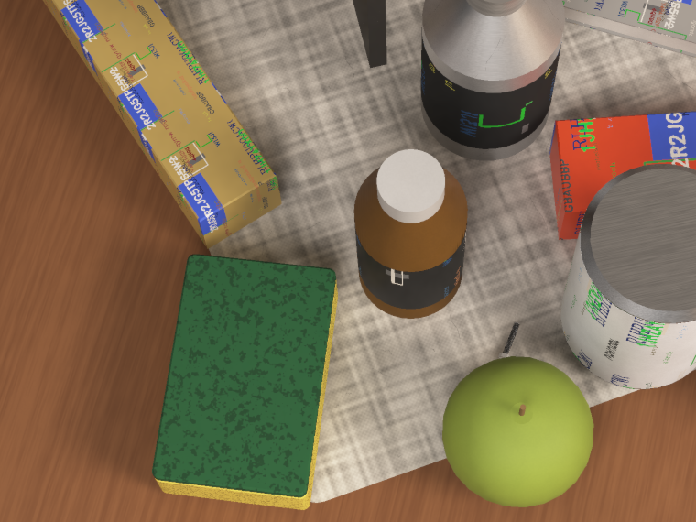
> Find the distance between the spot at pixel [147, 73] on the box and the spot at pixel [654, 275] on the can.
280 mm
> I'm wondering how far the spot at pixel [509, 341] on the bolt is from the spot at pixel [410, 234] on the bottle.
105 mm
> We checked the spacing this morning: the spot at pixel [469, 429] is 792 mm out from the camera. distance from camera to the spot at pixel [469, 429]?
792 mm
